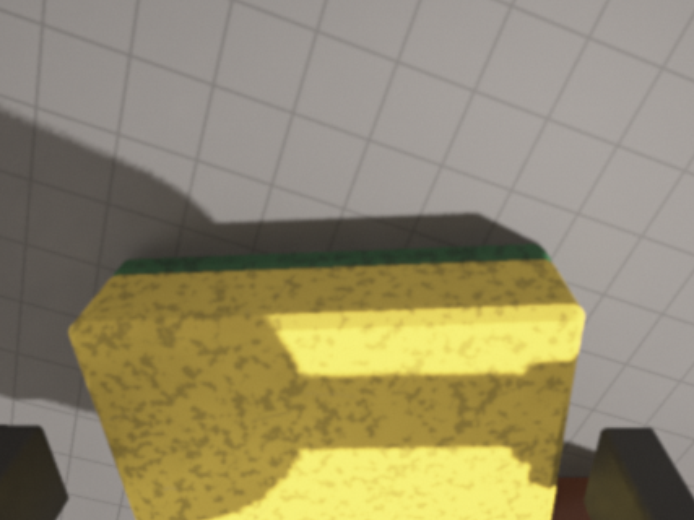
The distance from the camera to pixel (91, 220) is 0.11 m.
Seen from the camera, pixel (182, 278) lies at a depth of 0.11 m.
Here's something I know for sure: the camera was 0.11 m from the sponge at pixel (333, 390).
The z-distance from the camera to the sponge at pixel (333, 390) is 0.11 m.
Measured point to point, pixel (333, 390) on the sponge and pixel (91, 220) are 0.07 m apart.
